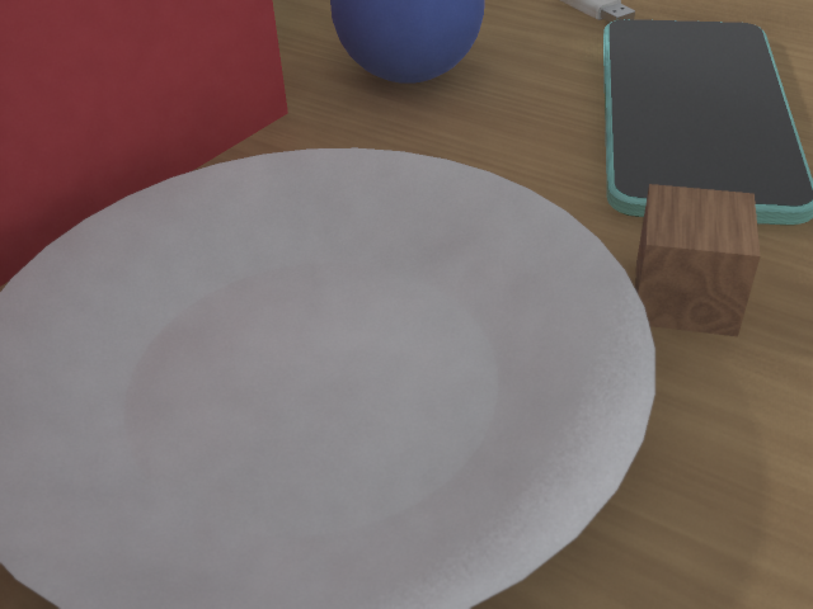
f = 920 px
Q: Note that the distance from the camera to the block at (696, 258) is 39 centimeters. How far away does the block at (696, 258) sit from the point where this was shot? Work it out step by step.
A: Depth = 39.0 cm (from the question)
So the depth is 39.0 cm.
